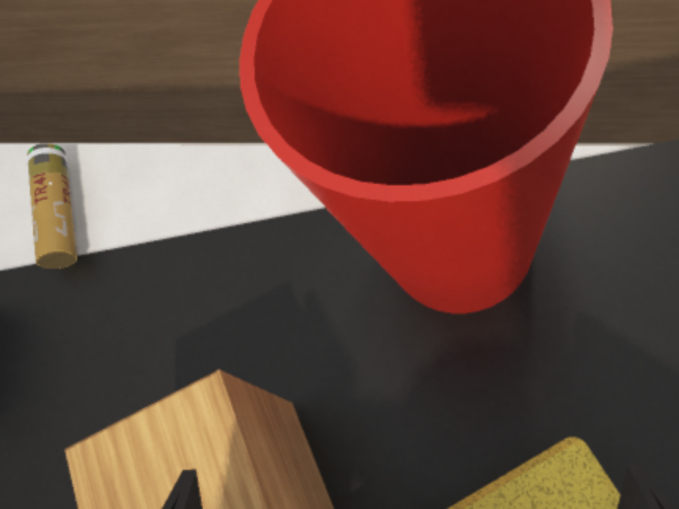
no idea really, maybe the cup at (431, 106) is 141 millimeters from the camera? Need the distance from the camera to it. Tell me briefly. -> Depth: 187 millimeters.
